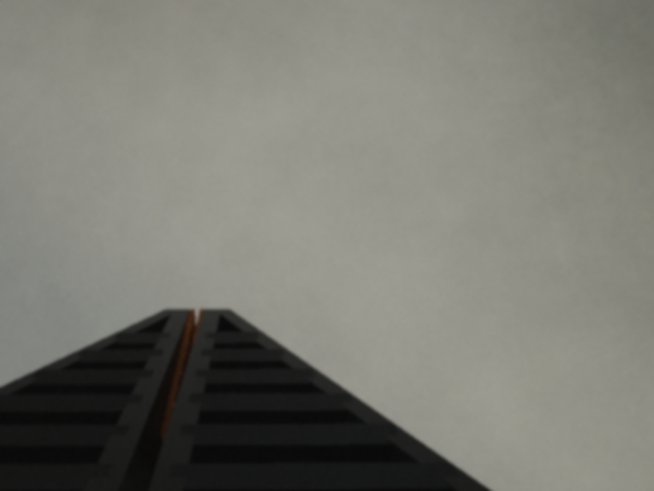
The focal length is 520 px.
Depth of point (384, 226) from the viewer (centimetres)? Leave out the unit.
19.9

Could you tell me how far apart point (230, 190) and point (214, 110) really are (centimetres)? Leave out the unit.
3.5

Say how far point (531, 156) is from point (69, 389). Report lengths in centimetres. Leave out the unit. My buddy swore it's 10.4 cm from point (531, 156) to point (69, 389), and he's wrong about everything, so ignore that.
18.8

